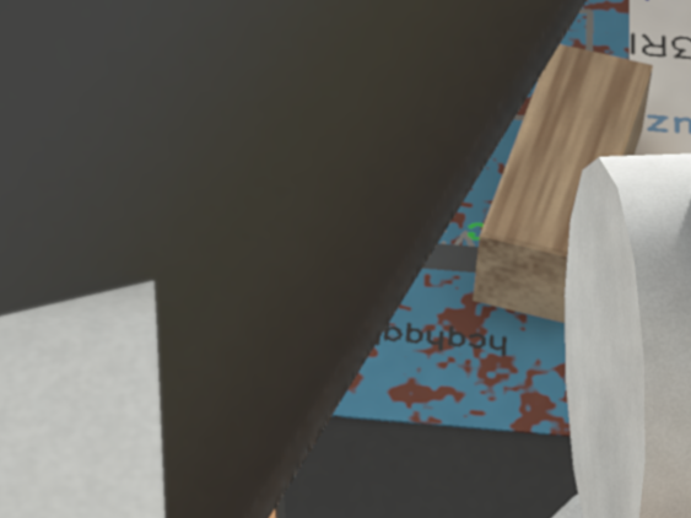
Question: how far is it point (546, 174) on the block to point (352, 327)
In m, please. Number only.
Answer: 0.624

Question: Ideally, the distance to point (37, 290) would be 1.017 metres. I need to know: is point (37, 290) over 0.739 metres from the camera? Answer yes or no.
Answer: no

